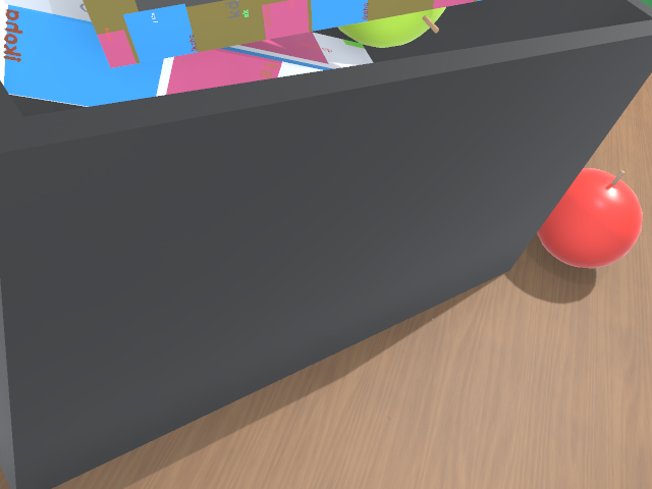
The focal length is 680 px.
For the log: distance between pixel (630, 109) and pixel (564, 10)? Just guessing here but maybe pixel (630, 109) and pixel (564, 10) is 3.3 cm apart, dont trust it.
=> ~34.1 cm
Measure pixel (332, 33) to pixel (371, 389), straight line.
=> ~25.2 cm
